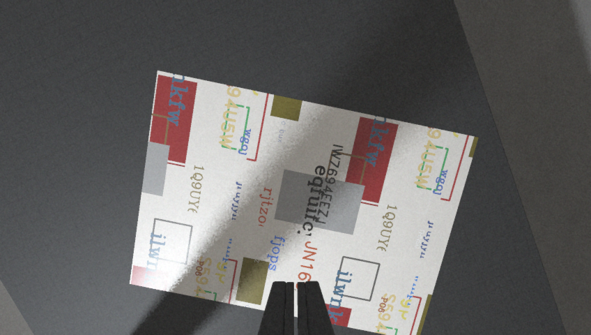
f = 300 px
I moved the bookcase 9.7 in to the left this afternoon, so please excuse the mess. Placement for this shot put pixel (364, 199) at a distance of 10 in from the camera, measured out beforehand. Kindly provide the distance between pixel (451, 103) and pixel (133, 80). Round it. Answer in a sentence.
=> It comes to 10 in.
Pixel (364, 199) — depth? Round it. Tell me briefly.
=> 10 in.
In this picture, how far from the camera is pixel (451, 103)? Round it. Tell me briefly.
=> Depth: 10 in.
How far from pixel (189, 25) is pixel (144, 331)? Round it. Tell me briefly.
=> Straight line: 11 in.
